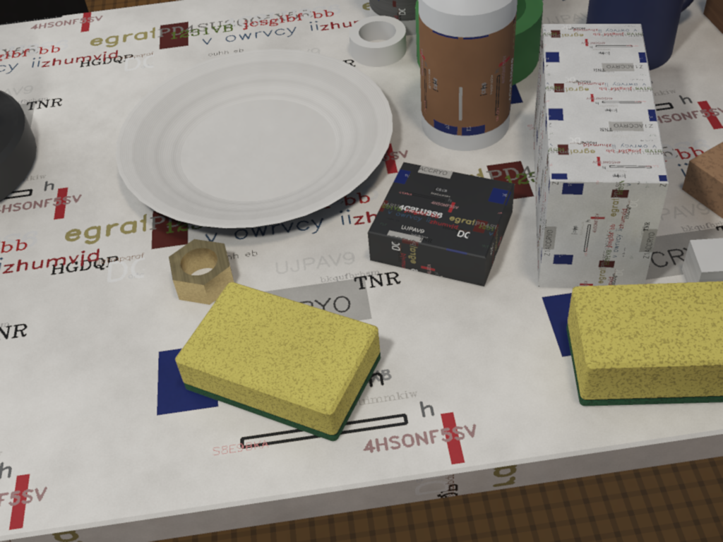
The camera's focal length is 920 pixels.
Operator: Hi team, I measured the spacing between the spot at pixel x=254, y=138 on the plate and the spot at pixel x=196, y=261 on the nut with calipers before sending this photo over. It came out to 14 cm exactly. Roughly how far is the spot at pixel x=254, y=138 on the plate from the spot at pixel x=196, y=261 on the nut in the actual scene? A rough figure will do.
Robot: The answer is 14 cm.
